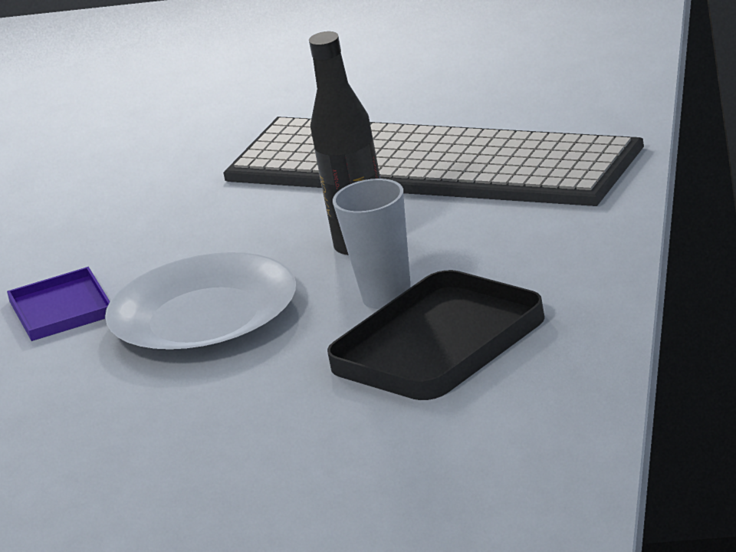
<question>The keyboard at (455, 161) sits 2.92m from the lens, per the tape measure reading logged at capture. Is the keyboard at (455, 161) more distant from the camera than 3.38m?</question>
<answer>No.</answer>
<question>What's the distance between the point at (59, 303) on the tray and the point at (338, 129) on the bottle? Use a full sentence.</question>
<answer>The 3D distance between the point at (59, 303) on the tray and the point at (338, 129) on the bottle comes to 0.27m.</answer>
